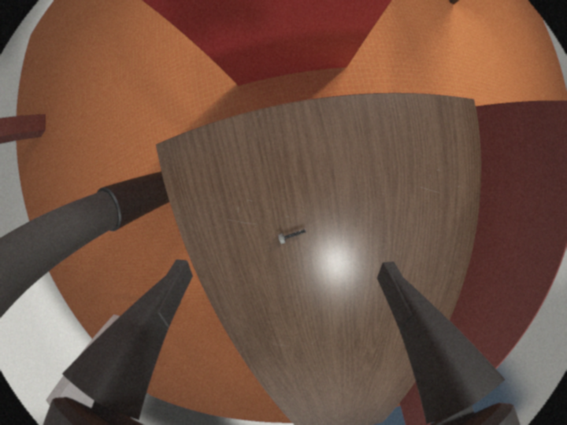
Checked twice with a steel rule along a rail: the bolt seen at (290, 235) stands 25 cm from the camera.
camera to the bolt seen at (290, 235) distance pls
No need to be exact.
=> Based on your figure, 25 cm.
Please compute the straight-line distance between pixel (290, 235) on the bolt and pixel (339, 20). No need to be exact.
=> 57 cm
